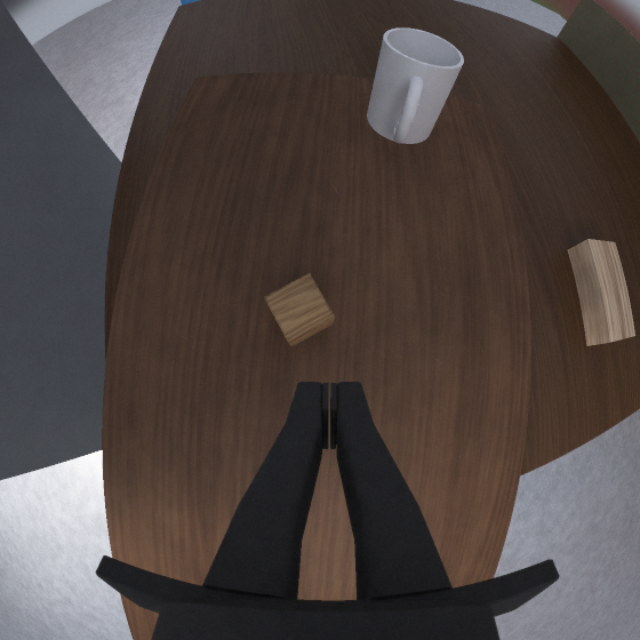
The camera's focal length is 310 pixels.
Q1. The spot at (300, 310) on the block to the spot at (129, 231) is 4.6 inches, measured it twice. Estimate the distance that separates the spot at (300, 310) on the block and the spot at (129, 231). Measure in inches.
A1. Straight line: 4.6 inches.

